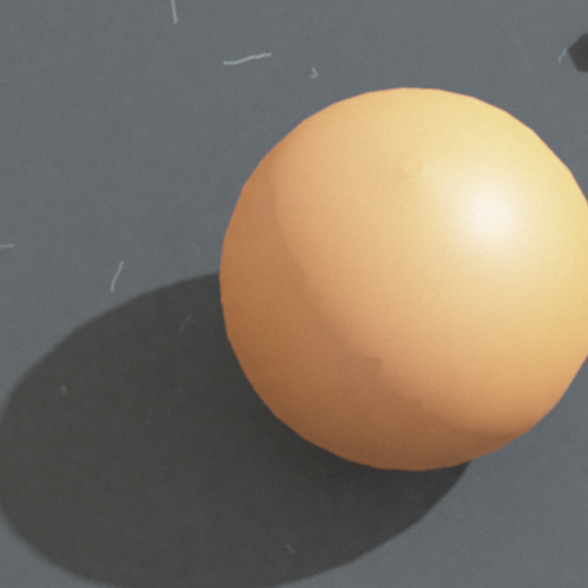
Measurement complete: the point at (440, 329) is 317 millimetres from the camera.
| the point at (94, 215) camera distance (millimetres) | 379 |
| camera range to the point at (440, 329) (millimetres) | 317 |
